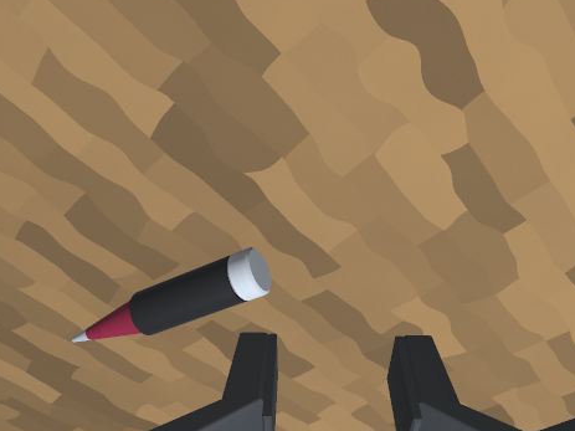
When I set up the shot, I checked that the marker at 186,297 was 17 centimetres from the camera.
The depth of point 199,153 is 15 centimetres.
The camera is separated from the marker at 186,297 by 17 centimetres.
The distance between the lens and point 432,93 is 14 centimetres.
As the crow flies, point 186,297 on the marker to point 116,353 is 8 centimetres.
